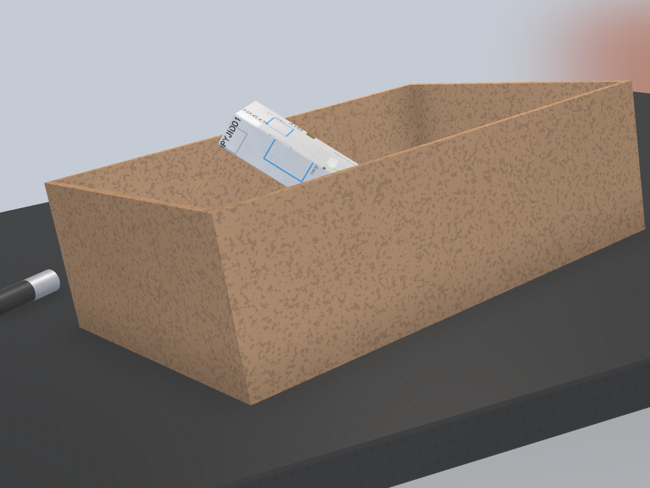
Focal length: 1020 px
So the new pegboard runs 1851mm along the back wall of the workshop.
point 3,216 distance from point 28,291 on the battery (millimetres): 475
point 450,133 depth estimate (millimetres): 963
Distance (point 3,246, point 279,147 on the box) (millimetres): 546
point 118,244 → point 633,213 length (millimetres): 400
